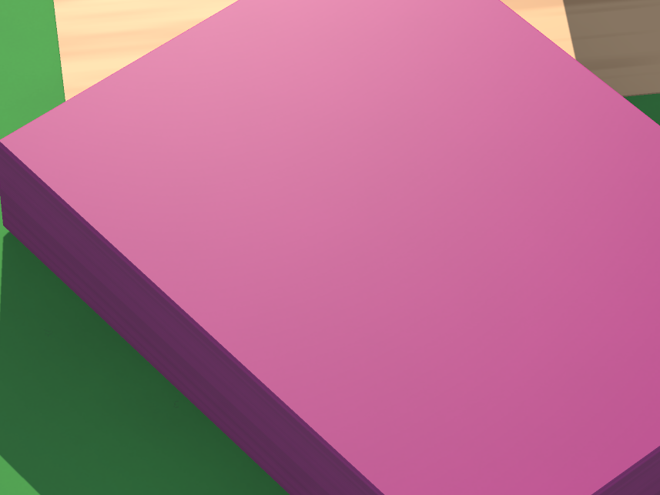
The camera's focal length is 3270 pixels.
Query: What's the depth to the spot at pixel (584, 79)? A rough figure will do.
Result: I'd estimate 79 cm.
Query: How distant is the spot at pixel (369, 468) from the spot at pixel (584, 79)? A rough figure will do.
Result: 13 cm
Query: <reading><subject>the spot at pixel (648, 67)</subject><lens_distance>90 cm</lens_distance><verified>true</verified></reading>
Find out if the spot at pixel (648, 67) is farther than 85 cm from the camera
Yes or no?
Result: Yes.
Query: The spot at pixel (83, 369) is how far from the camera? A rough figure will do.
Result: Depth: 83 cm.
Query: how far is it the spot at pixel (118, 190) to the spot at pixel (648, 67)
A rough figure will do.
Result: 16 cm
